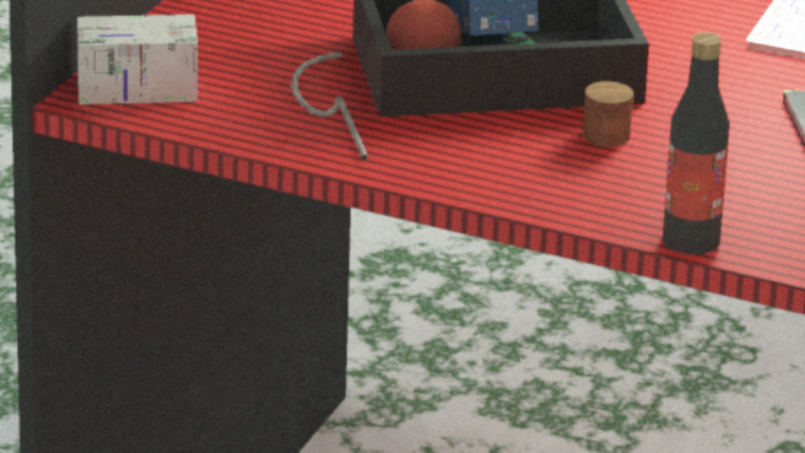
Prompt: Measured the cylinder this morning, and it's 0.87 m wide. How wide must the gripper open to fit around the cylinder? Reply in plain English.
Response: I think there's been a mix-up: it looks like 0.05 m, not 0.87 m.

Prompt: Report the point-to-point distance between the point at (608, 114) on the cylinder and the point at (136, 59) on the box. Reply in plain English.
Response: My estimate is 0.52 m.

